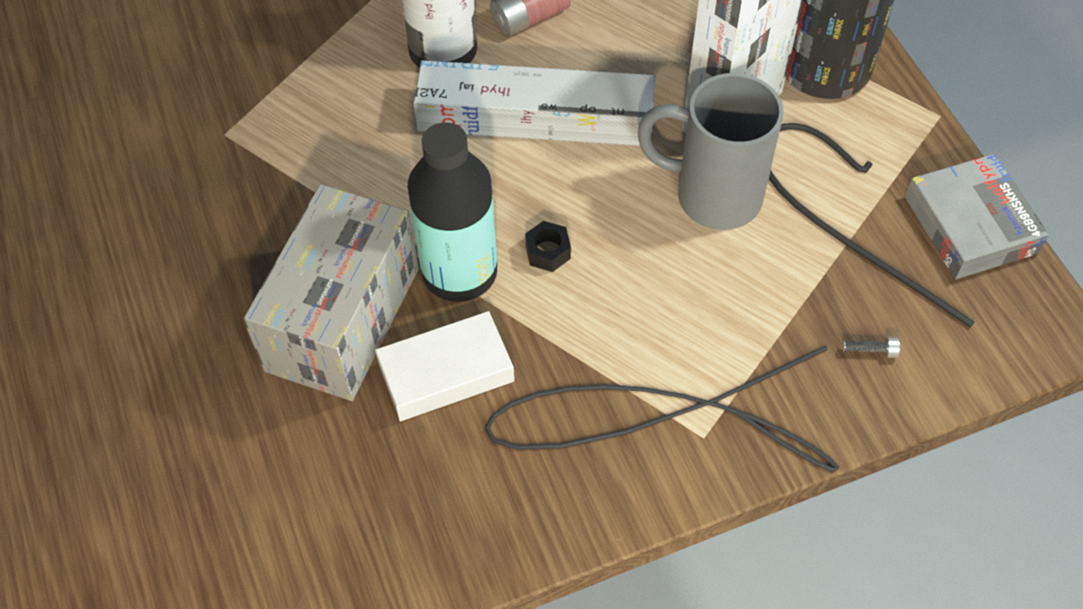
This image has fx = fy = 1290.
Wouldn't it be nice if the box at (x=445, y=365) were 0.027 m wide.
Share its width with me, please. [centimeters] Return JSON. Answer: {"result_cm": 5.4}
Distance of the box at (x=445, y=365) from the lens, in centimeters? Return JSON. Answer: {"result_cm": 91.1}
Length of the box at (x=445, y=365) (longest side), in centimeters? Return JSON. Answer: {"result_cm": 8.7}
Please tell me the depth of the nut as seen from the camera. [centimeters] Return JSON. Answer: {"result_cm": 98.5}
